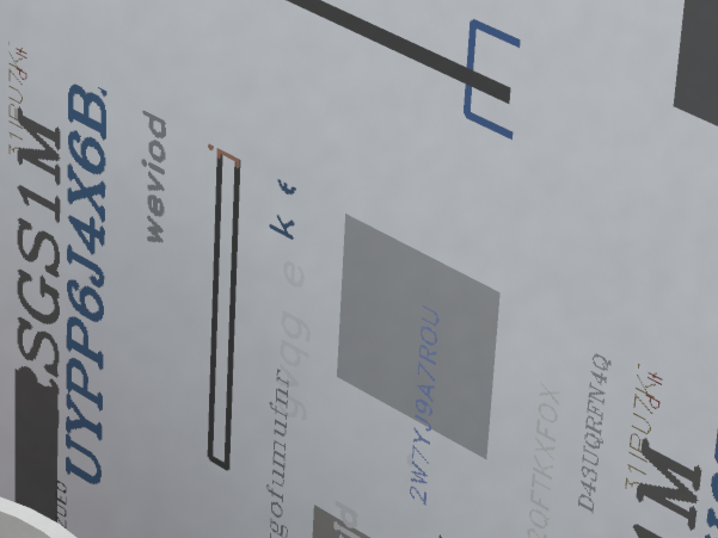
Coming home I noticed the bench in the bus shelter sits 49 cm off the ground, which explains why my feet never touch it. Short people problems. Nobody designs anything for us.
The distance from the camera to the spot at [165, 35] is 50 cm.
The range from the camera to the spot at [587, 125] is 45 cm.
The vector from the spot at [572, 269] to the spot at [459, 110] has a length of 3 cm.
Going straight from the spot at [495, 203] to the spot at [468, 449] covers 4 cm.
